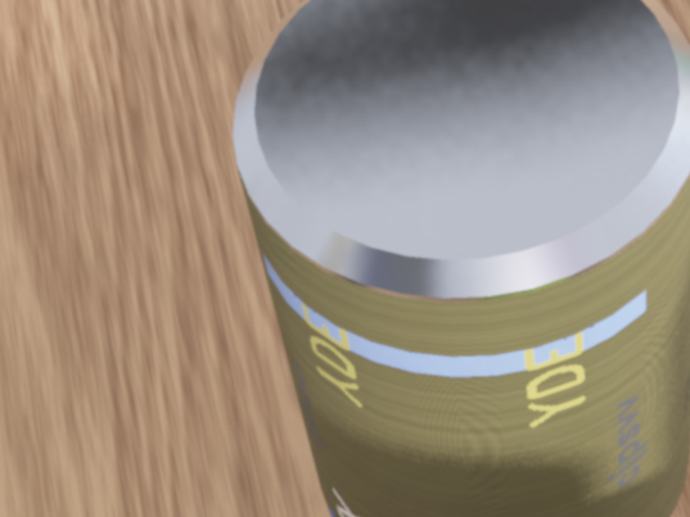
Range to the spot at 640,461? Around 33.7cm.
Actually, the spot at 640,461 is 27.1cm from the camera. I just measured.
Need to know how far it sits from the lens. It's 27.1cm, as stated.
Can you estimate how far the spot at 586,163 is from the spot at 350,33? 3.8cm
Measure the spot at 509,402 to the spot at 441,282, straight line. I get 2.6cm.
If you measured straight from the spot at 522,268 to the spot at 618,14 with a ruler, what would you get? 4.1cm
